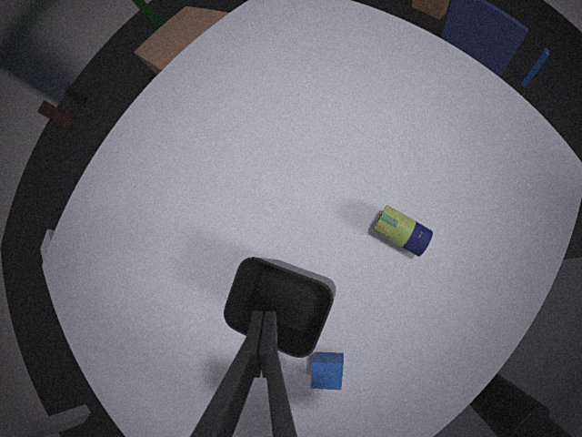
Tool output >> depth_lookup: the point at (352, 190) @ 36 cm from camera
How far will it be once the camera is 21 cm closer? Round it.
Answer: 15 cm
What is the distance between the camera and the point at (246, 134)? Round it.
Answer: ~42 cm
